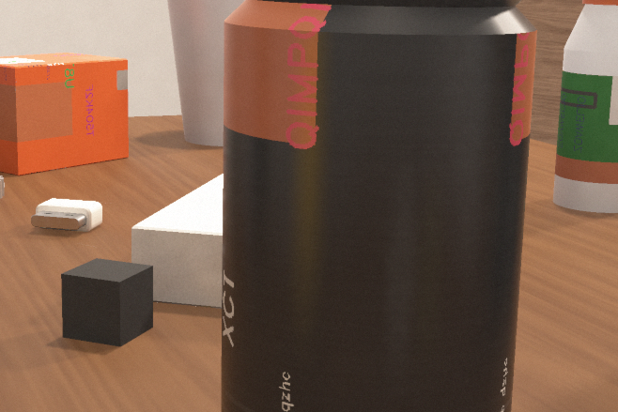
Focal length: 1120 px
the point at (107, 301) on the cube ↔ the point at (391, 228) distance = 6.2 inches
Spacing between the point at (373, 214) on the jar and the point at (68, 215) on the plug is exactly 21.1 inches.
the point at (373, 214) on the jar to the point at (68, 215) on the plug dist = 21.1 inches
